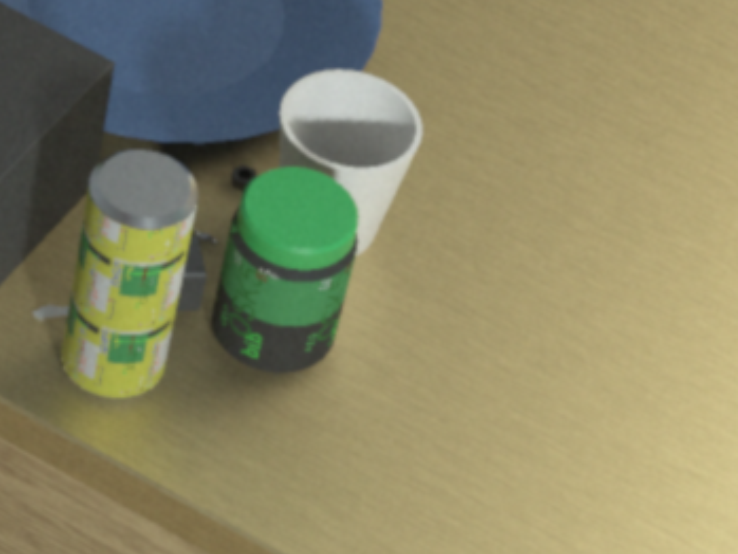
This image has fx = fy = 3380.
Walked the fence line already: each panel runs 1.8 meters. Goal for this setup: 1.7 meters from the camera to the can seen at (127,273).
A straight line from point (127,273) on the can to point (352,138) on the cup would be 0.2 meters long.
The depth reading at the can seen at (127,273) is 1.6 meters.
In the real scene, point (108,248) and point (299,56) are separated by 0.3 meters, point to point.
